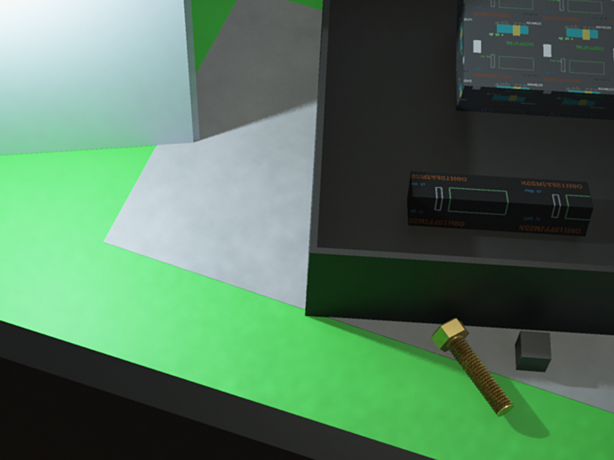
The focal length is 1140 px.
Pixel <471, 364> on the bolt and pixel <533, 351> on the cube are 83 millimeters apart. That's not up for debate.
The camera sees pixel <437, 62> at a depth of 1836 millimeters.
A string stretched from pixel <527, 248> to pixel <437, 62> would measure 368 millimeters.
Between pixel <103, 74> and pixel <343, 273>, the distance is 441 millimeters.
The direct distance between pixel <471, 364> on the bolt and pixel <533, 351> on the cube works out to 83 millimeters.
